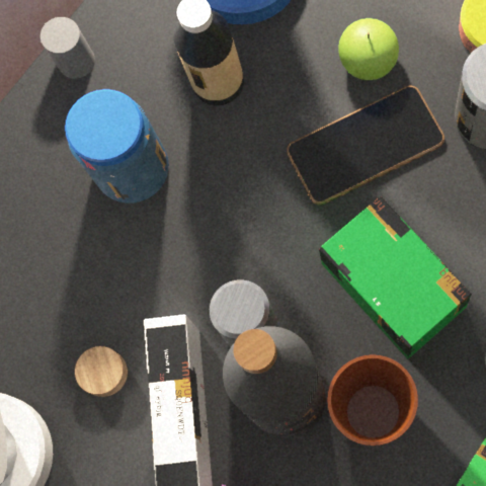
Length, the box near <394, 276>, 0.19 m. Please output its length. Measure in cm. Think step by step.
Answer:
Actual size ≈ 19.0 cm (your figure)
No estimate is needed, so the answer is 19.0 cm.
